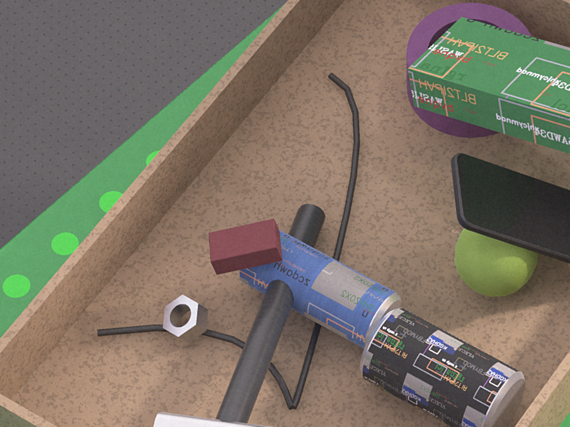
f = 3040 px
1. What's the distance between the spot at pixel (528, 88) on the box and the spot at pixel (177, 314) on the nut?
Around 0.35 meters, point to point.
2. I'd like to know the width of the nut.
It's about 0.04 meters across.
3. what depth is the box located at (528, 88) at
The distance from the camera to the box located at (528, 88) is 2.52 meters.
You said it's 2.52 meters.
